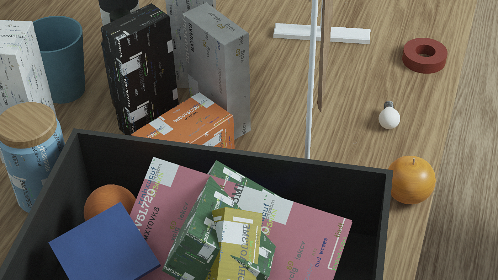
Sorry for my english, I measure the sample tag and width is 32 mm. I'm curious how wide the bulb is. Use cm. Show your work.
Distance from the camera: about 113.3 cm
Endpoints: (378, 120), (396, 111)
Apparent size = sqrt((396 - 378)^2 + (120 - 111)^2) = 20 px
Focal length: about 780 px
Actual size = distance from the camera * apparent size / focal length = 113.3 * 20 / 780 = 2.9 cm
